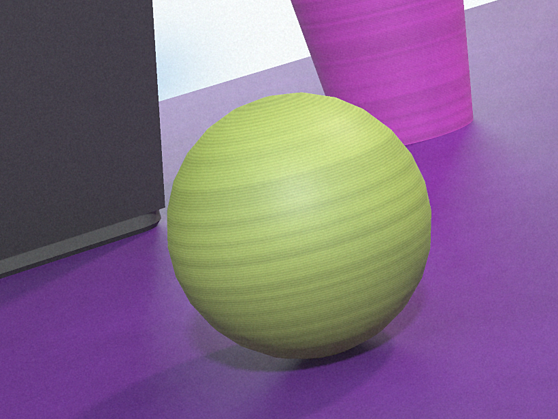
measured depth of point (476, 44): 75.8 cm
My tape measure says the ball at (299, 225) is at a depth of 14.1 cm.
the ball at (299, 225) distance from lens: 14.1 cm
